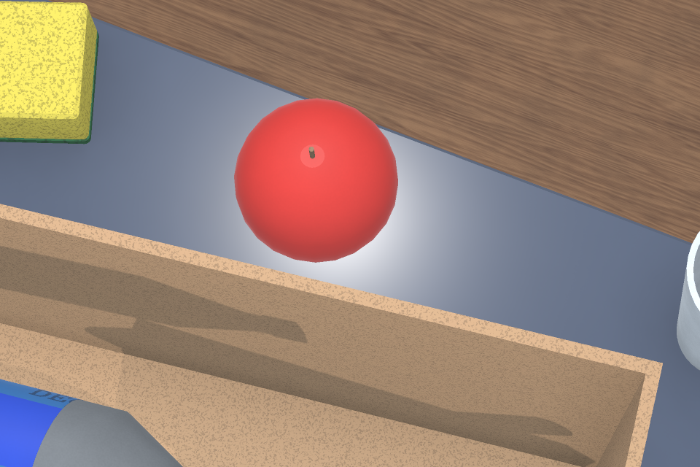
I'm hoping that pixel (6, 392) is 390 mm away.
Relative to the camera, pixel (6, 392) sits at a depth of 760 mm.
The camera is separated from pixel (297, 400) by 954 mm.
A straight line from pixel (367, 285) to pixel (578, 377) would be 225 mm long.
